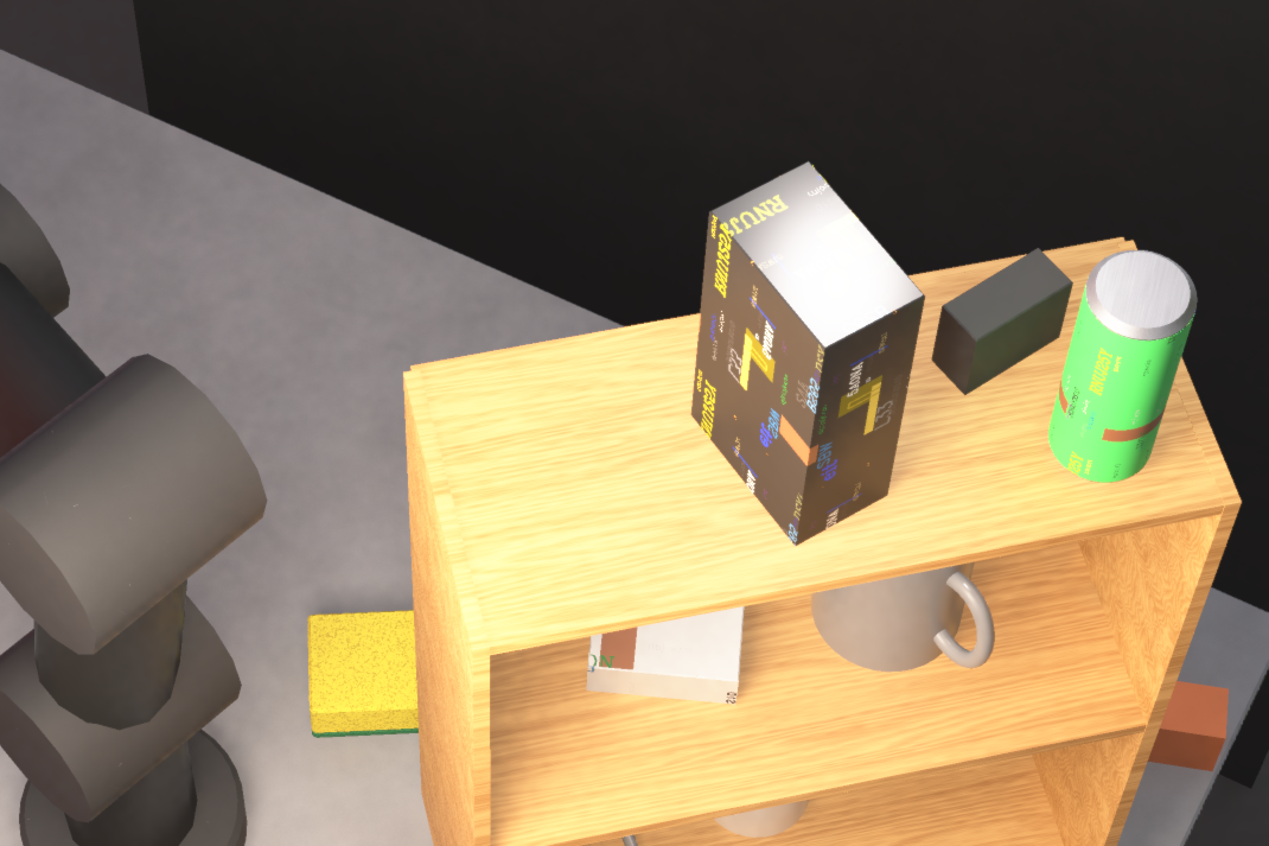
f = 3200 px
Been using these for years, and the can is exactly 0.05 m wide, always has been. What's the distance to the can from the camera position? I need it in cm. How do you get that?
True span ≈ 5.0 cm (from the question)
Edge pixels: (1069, 350), (1172, 382)
Span in the image = √((1172 − 1069)² + (382 − 350)²) = 108 px
Depth = focal length × true span ÷ span in the image = 3200 × 5.0 ÷ 108 = 148.1 cm
